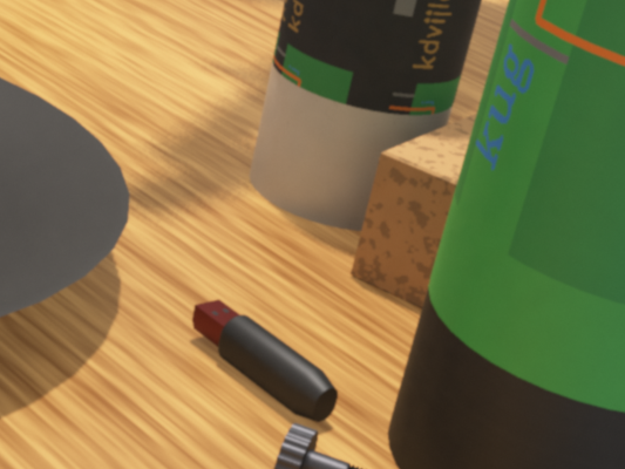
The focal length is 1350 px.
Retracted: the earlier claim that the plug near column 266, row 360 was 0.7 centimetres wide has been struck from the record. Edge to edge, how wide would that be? Close to 1.2 centimetres.
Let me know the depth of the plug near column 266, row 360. Roughly 32.4 centimetres.
